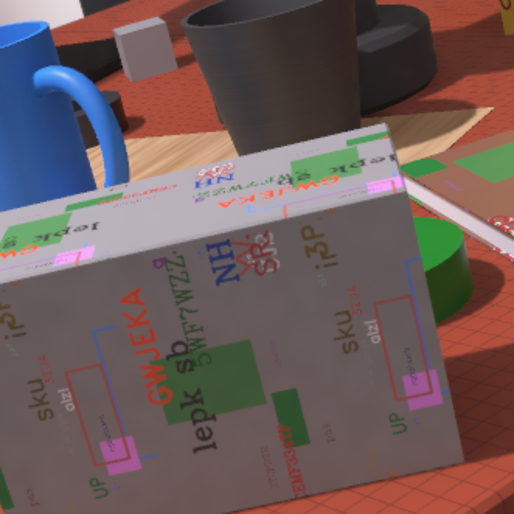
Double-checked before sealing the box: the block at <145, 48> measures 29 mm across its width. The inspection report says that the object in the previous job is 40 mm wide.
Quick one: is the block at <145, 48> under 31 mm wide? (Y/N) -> Y
